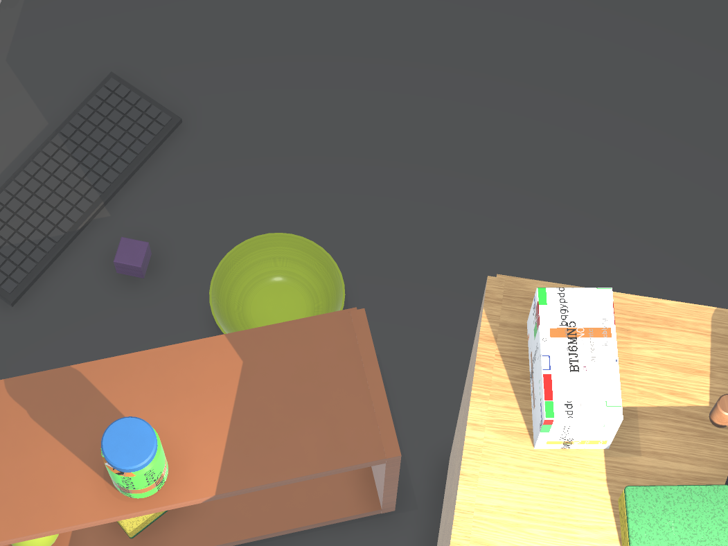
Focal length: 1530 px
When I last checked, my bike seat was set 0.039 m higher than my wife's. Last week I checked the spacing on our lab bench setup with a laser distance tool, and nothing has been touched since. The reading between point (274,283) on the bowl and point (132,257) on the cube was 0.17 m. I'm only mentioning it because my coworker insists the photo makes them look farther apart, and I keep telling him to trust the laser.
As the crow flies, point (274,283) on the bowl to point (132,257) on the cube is 0.17 m.
